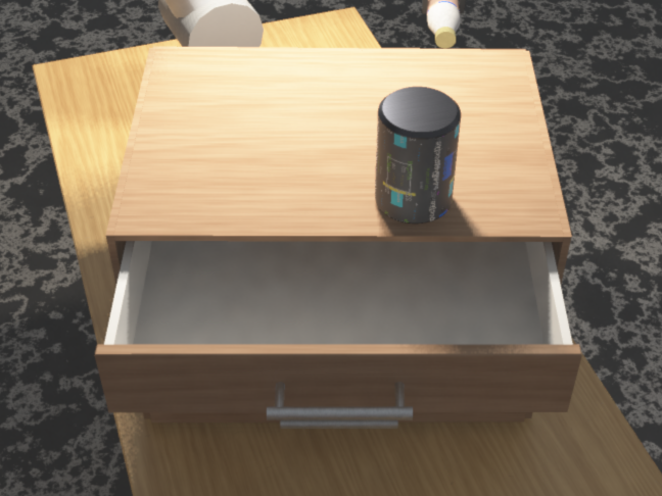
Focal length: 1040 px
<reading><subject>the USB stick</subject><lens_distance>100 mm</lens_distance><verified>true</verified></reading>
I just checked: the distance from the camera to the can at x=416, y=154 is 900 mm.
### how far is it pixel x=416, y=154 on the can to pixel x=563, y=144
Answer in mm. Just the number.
1683

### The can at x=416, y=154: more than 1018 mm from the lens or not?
no

